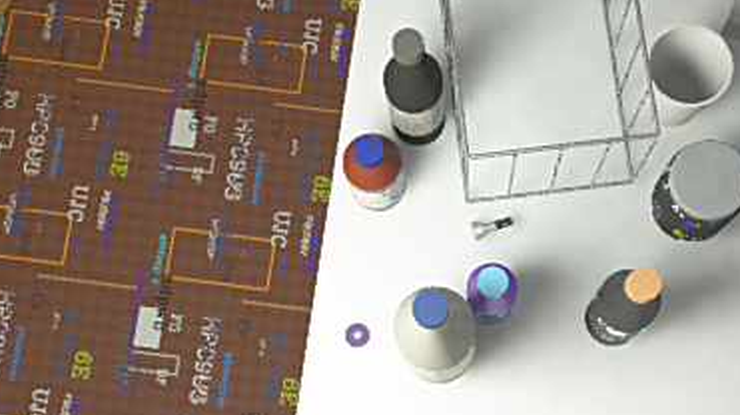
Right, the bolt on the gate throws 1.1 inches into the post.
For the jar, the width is 3.3 inches.
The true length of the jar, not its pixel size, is 4.6 inches.
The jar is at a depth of 45.4 inches.
